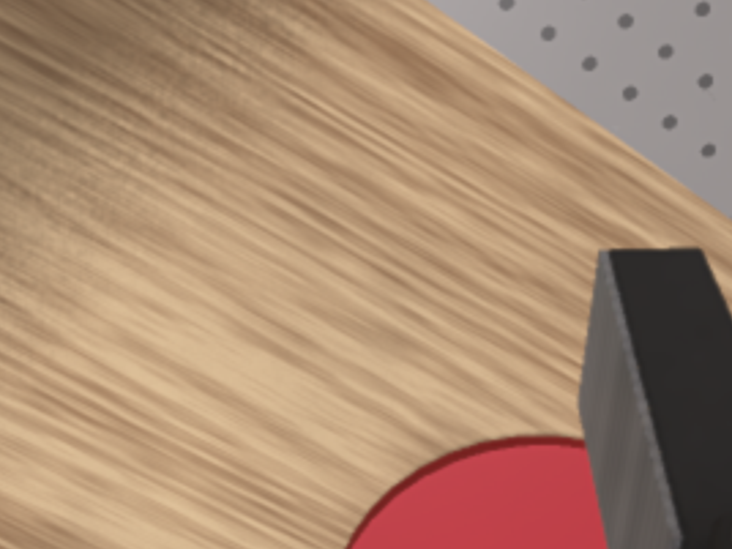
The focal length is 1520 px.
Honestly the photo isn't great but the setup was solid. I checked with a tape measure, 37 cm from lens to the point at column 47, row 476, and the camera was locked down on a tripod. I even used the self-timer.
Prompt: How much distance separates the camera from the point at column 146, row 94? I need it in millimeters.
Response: around 327 millimeters

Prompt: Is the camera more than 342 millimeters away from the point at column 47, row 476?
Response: yes

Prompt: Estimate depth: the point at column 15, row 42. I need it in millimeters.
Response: around 319 millimeters

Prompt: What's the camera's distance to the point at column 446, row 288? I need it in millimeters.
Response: around 357 millimeters

